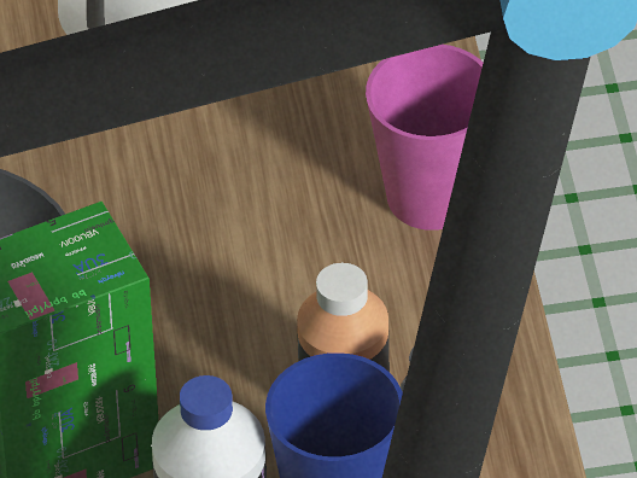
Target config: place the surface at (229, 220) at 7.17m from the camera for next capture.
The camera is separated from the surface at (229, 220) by 3.36m.
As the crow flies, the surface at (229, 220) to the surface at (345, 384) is 0.24m.
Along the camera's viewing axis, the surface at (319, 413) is 3.17m out.
